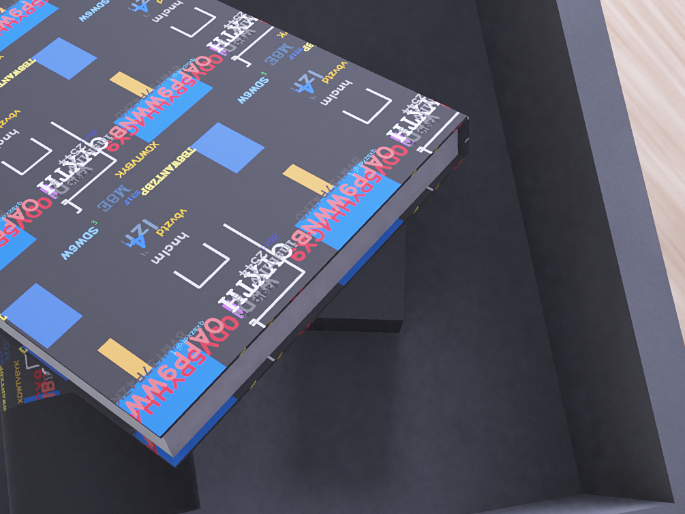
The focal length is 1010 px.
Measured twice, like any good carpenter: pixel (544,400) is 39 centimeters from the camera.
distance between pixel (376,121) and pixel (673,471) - 12.4 centimeters
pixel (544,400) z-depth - 39 centimeters
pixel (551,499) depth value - 38.2 centimeters
